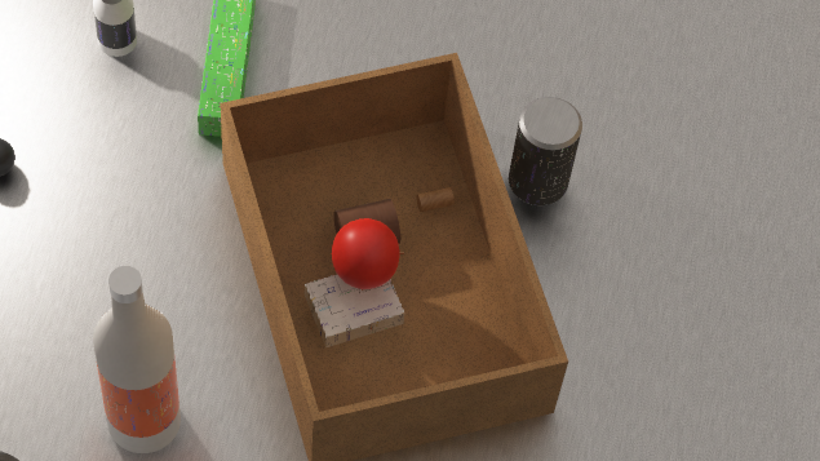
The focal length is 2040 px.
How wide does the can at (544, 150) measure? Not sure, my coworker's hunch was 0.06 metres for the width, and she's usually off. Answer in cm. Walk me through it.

Depth ≈ 214.7 cm
Edges: (515, 144), (574, 157)
Apparent span = √((574 − 515)² + (157 − 144)²) = 60 px
True span = depth × apparent span ÷ focal length = 214.7 × 60 ÷ 2040 = 6.3 cm
